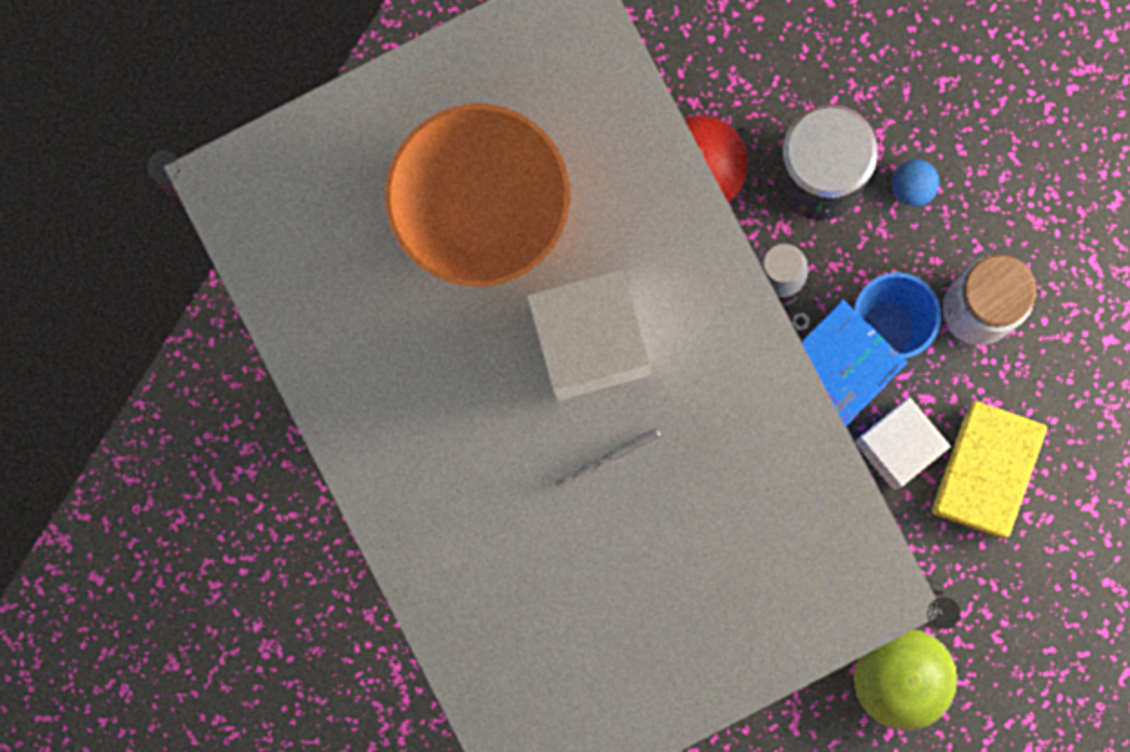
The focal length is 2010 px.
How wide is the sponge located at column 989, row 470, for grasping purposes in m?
That'd be about 0.07 metres.
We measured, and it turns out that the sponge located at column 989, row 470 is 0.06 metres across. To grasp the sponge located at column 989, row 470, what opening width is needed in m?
0.06 metres
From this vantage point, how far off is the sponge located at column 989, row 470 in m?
Depth: 1.52 metres.
